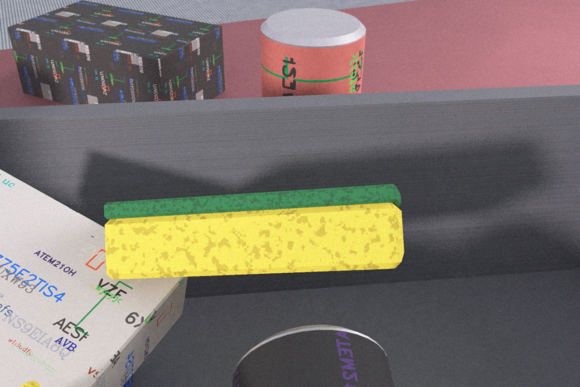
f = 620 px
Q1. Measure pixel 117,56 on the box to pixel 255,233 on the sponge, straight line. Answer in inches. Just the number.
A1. 14

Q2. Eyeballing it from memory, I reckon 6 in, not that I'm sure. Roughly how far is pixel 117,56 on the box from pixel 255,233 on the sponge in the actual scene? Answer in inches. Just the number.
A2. 14

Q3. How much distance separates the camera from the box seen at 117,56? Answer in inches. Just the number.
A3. 20

